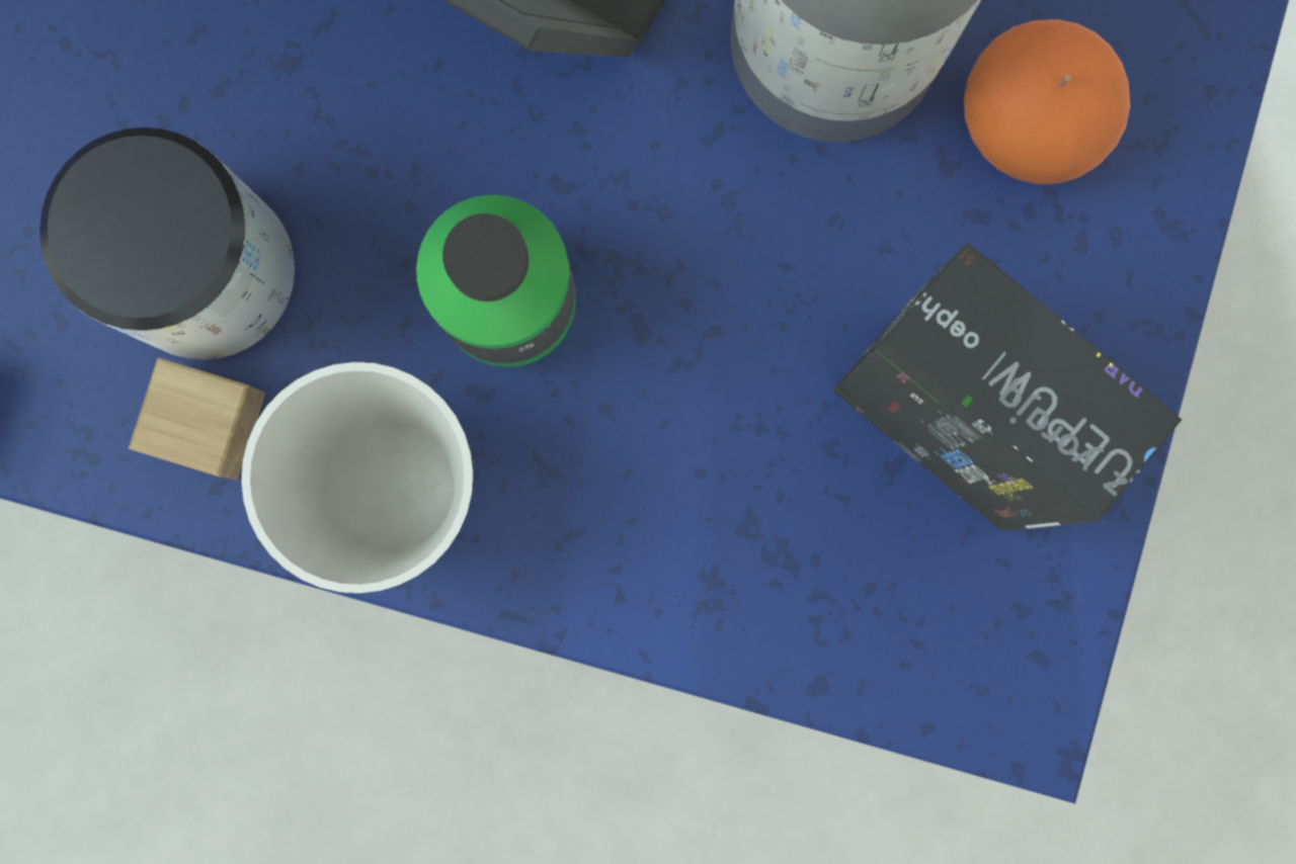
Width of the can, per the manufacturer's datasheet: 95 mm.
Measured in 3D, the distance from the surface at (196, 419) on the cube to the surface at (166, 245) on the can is 123 mm.
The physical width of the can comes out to 95 mm.
